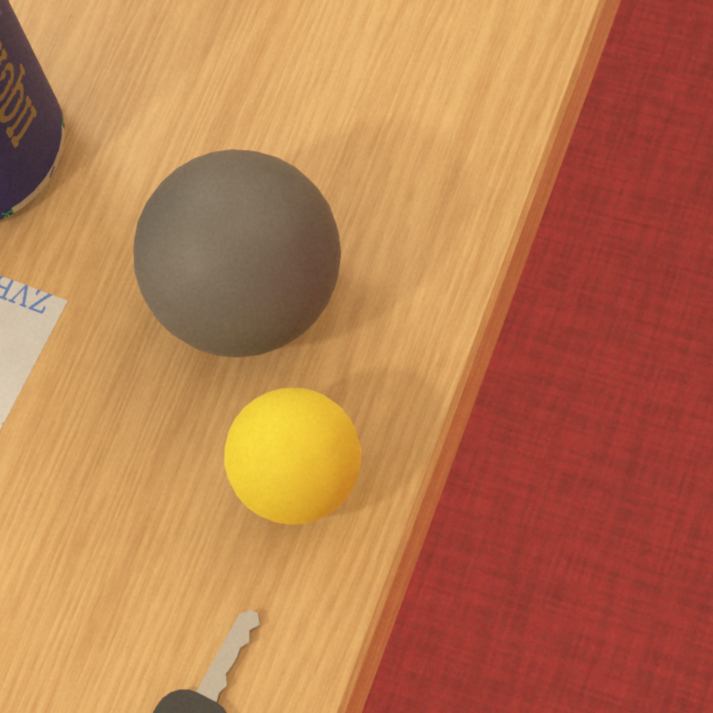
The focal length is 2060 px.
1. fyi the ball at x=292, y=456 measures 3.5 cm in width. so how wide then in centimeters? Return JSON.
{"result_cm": 3.5}
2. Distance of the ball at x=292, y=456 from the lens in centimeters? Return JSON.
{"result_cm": 52.2}
